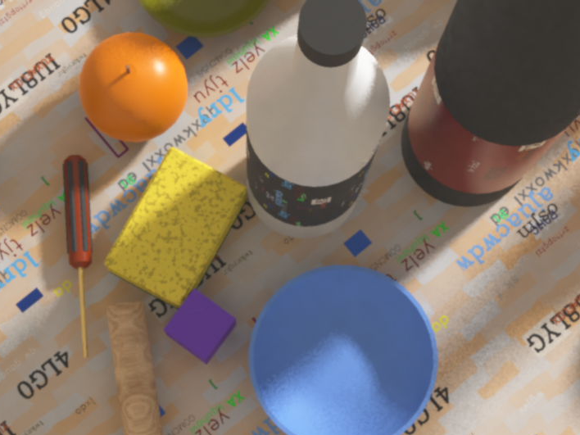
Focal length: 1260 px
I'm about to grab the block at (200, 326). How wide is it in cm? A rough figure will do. 4
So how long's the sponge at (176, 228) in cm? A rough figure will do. 9
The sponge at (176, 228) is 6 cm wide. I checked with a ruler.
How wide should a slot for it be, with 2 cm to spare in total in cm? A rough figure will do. 8
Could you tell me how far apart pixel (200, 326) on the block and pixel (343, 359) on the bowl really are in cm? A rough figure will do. 10
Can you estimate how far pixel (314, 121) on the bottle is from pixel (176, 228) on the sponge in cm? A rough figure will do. 21
